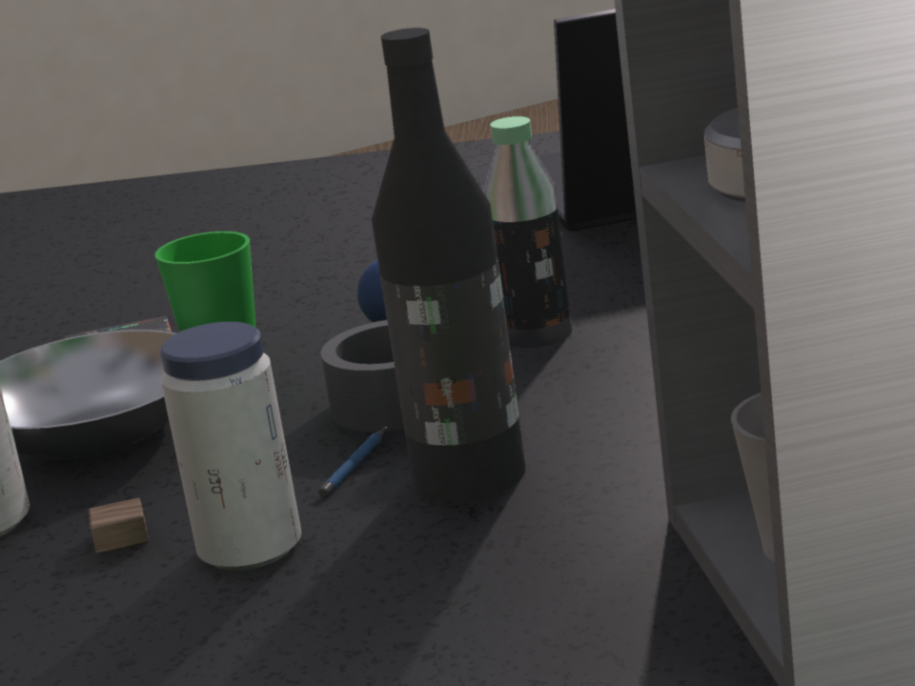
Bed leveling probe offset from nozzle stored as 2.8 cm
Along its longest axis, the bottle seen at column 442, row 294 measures 30.6 cm.
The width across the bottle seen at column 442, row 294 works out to 7.5 cm.
